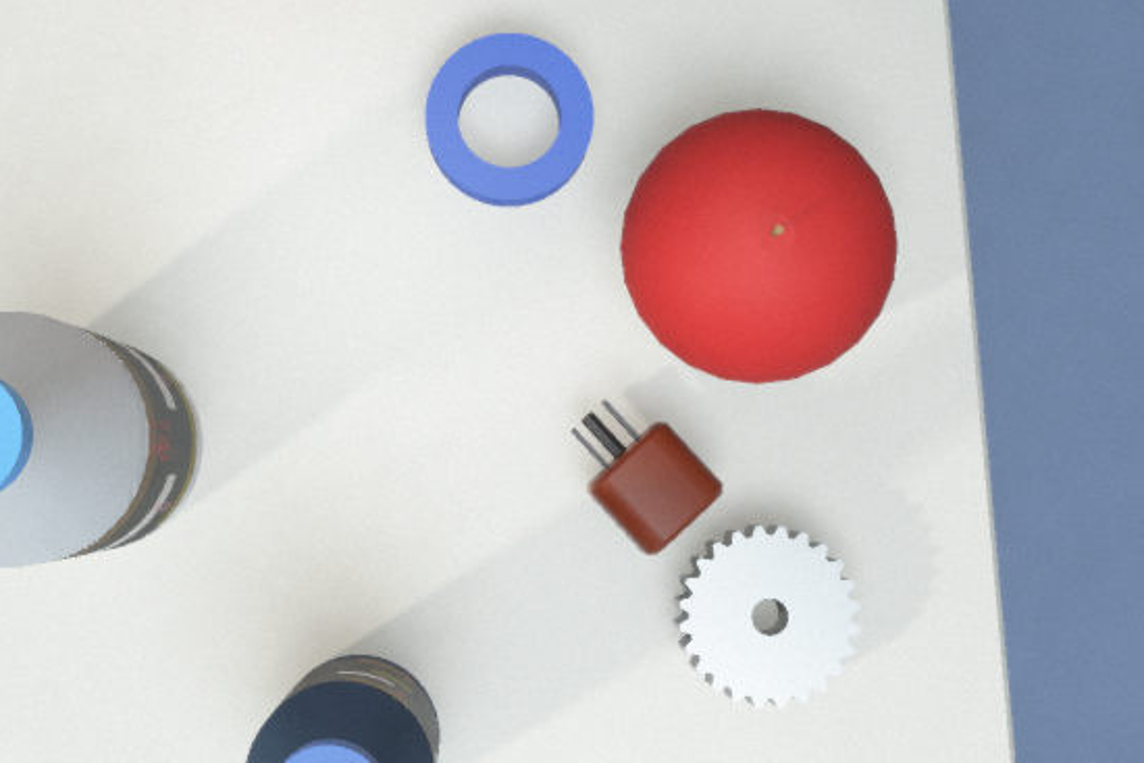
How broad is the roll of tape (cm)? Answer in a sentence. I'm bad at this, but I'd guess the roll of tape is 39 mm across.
The true width of the roll of tape is 5.1 cm.
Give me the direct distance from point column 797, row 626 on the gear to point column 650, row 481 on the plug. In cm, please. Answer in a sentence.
The straight-line distance between point column 797, row 626 on the gear and point column 650, row 481 on the plug is 6.4 cm.
